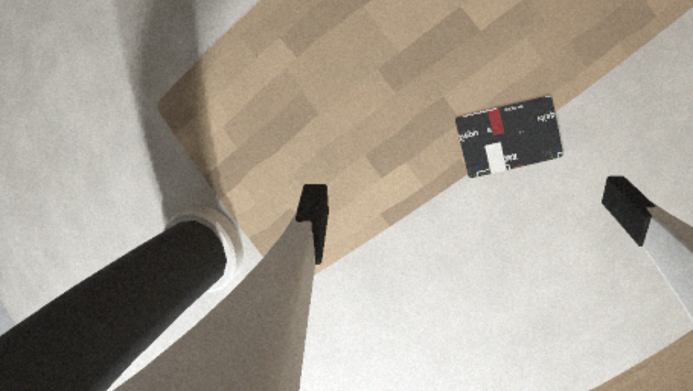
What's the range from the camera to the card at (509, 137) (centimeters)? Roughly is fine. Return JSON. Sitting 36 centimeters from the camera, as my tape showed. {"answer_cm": 36}
